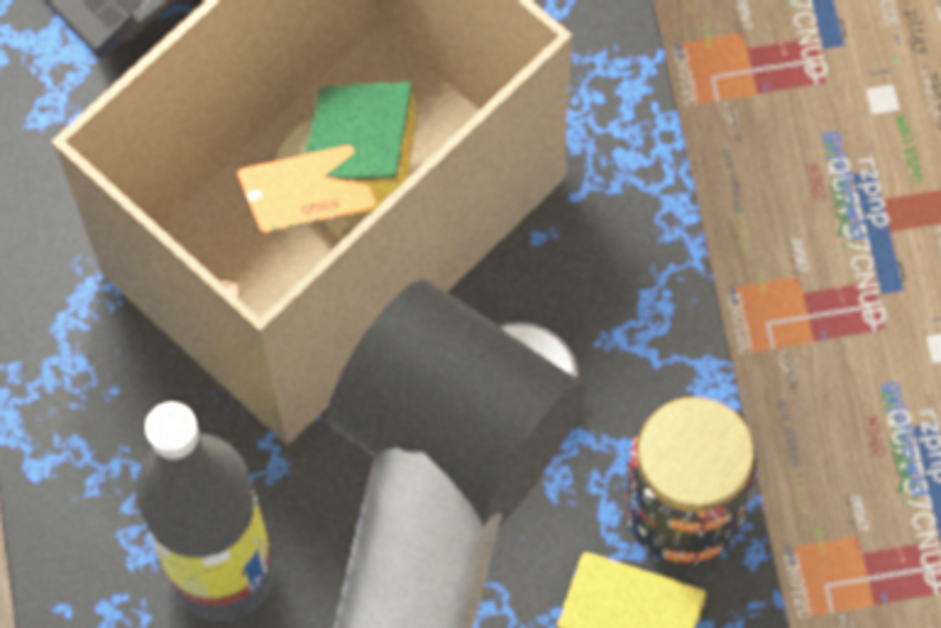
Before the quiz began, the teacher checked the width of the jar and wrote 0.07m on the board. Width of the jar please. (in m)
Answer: 0.07
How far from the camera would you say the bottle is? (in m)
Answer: 1.43
